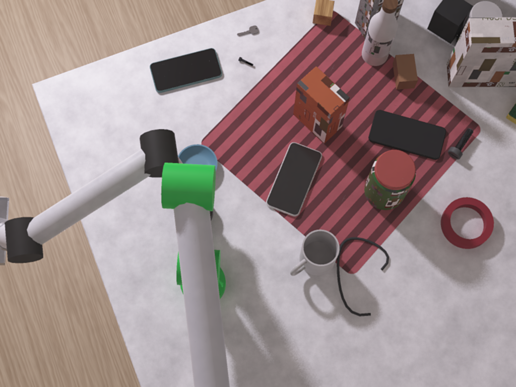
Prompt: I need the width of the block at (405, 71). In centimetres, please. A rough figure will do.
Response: 5

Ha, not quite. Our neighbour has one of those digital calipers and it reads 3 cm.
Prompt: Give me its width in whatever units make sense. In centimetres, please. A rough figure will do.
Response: 3

